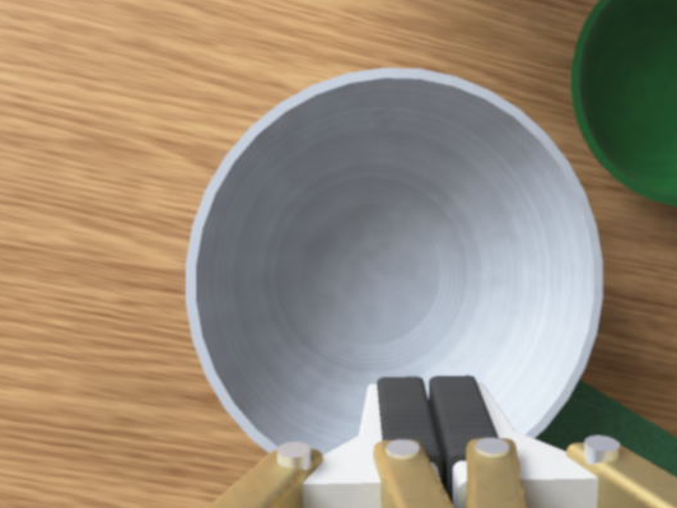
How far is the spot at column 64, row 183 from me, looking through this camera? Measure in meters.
Approx. 0.284 meters.
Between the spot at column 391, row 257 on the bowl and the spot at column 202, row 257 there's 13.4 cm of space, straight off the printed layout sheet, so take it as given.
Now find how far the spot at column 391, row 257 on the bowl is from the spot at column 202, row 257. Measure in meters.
0.134 meters.
